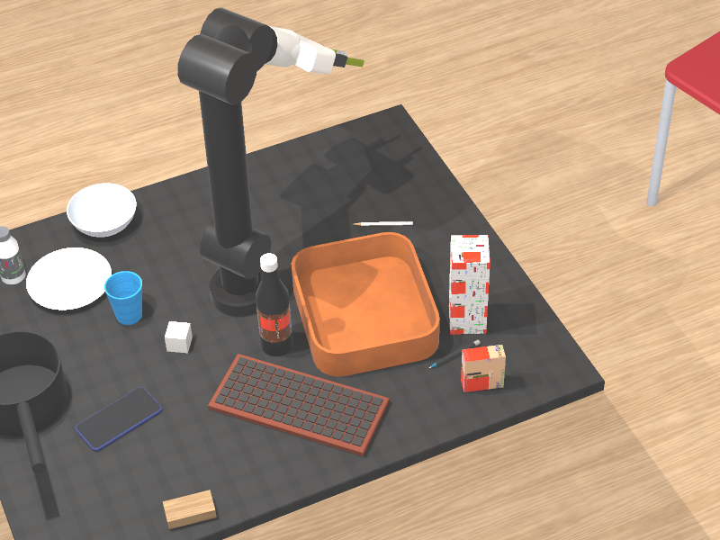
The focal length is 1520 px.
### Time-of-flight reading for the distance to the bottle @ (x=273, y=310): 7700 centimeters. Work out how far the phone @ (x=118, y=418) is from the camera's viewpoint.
272 centimeters

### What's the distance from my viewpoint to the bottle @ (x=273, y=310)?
7700 centimeters can't be right. It looks like about 273 centimeters.

